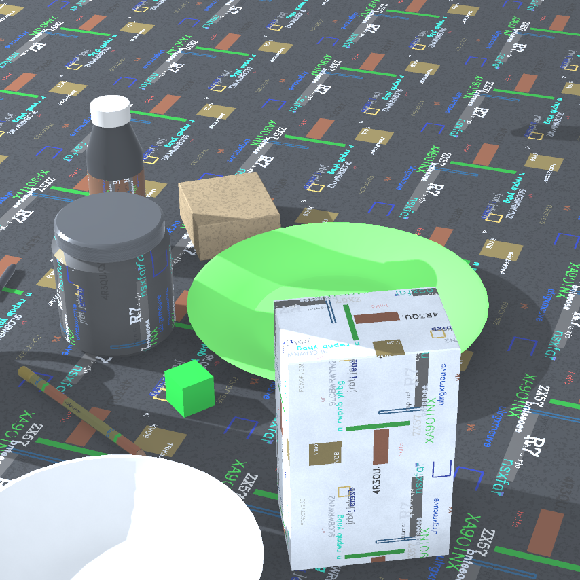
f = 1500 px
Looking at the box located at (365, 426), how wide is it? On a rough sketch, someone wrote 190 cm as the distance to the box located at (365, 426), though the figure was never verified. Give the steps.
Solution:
Depth ~ 87.2 cm
Edges: (277, 430), (456, 426)
Size in the image = sqrt((456 - 277)**2 + (430 - 426)**2) = 179 px
Physical size = depth * size in the image / focal length = 87.2 * 179 / 1500 = 10.4 cm
